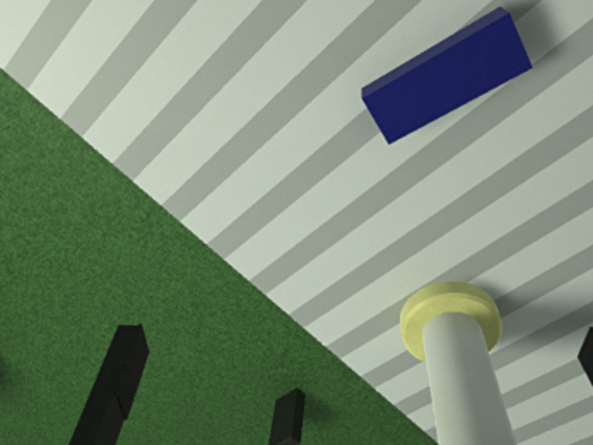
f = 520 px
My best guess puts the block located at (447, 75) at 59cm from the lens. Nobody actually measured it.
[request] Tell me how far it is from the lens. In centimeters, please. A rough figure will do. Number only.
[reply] 36
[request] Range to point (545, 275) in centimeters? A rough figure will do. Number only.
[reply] 46
